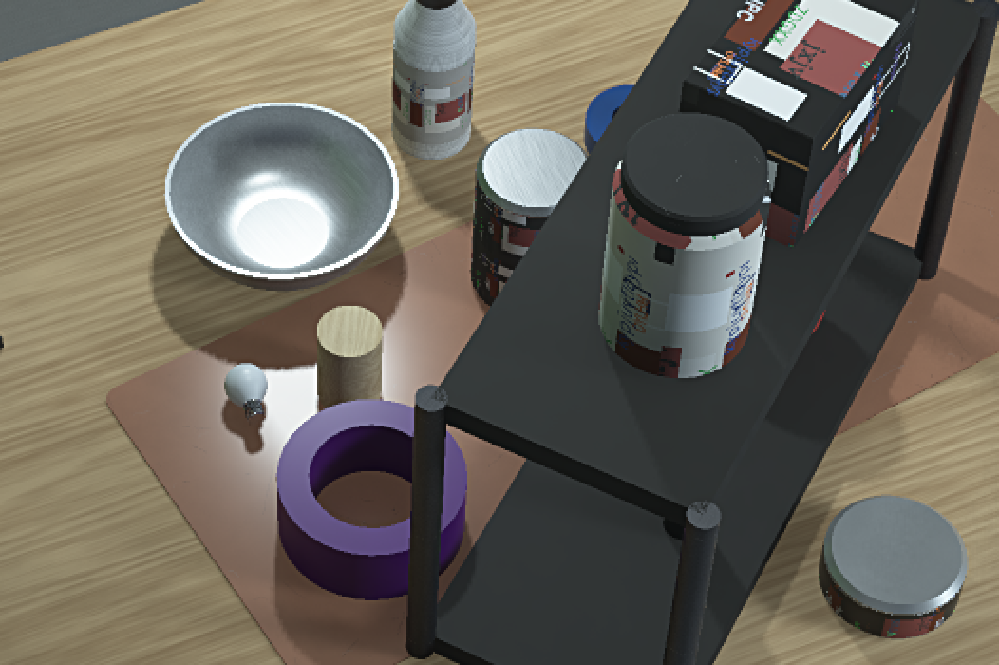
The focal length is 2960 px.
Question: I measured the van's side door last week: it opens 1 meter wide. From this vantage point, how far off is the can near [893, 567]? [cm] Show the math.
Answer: Physical size: about 8.2 cm
Opposite edges: (823, 549), (962, 584)
Apparent size = sqrt((962 - 823)^2 + (584 - 549)^2) = 143 px
Distance from the camera = focal length * physical size / apparent size = 2960 * 8.2 / 143 = 169.7 cm
